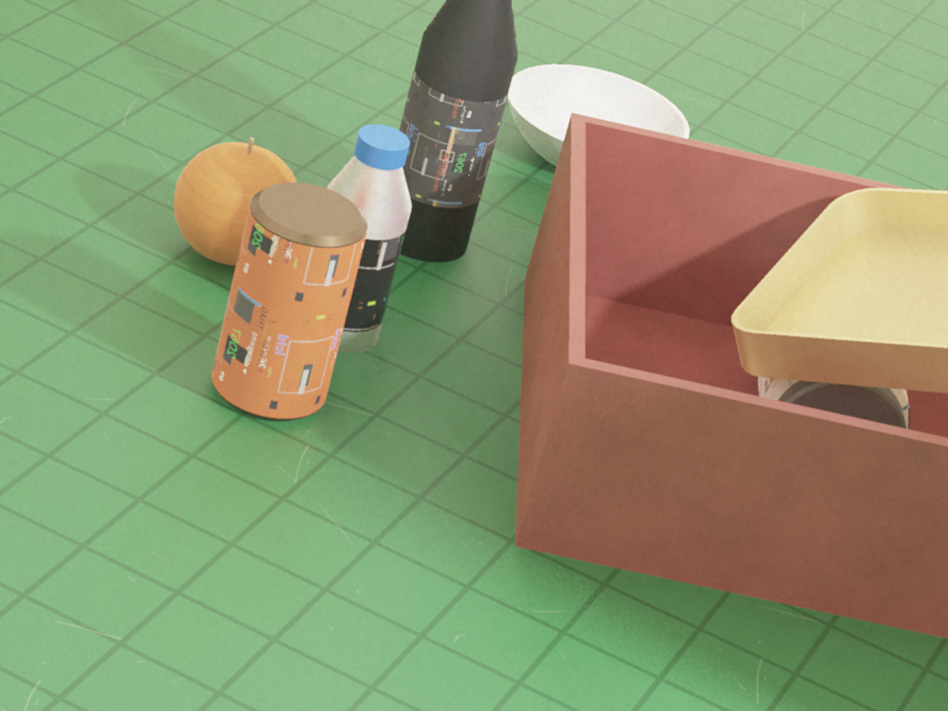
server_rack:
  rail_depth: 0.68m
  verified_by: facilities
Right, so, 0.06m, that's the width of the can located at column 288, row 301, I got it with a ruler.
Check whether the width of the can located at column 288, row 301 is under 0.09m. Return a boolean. True
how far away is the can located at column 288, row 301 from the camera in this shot The camera is 1.56m from the can located at column 288, row 301.
